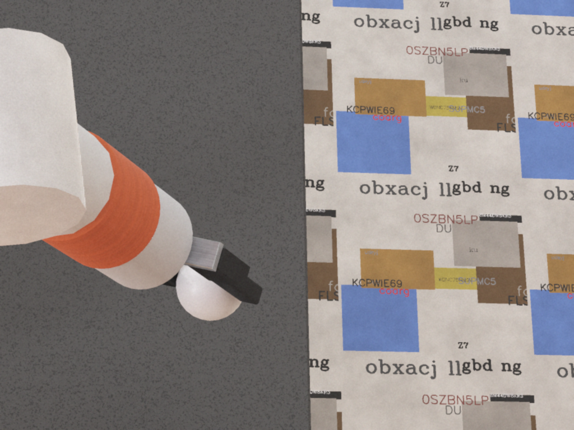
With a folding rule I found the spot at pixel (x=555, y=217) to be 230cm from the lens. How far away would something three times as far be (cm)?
690cm
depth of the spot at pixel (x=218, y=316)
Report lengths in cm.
123.3cm
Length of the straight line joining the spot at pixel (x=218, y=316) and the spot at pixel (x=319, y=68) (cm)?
113.7cm
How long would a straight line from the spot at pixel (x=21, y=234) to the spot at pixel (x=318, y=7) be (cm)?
142.2cm
